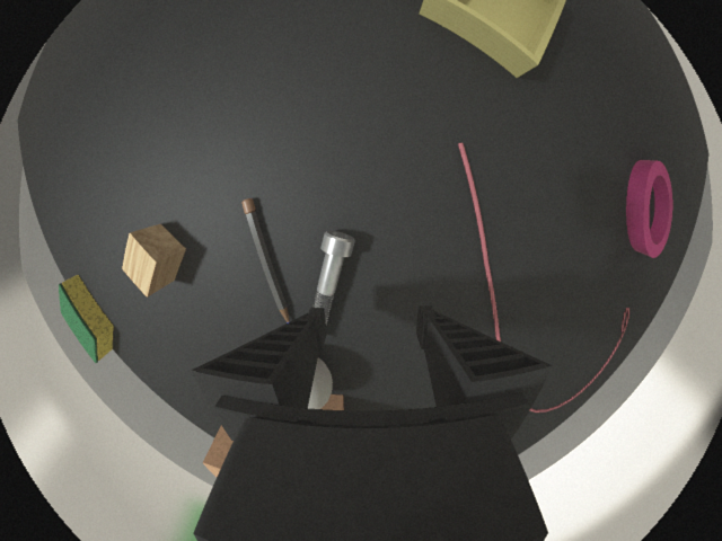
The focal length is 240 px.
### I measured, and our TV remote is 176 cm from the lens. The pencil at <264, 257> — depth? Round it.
15 cm.

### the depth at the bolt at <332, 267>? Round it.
14 cm.

